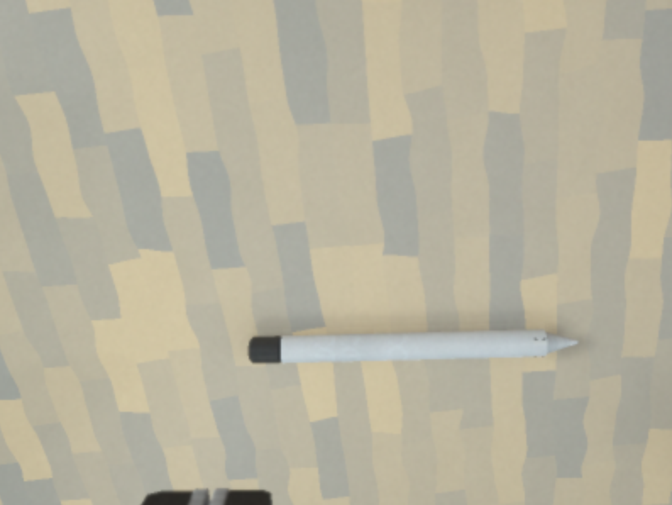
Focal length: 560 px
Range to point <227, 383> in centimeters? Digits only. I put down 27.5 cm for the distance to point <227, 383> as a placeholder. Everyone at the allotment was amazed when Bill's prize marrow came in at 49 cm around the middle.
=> 18.5
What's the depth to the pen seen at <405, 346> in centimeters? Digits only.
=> 16.7
